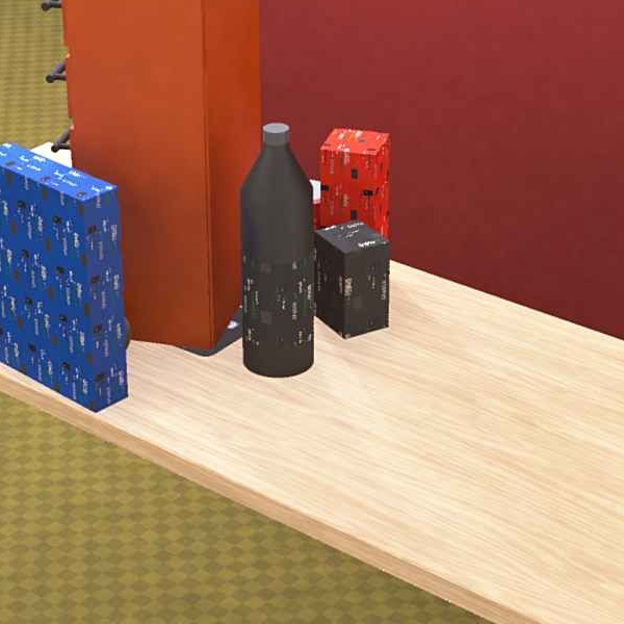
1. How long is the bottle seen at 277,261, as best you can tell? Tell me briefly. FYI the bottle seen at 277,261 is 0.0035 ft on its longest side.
That 0.0035 ft doesn't fit this picture. I'd estimate 1 ft.
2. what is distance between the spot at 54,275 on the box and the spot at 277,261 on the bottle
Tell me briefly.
My estimate is 0.9 ft.
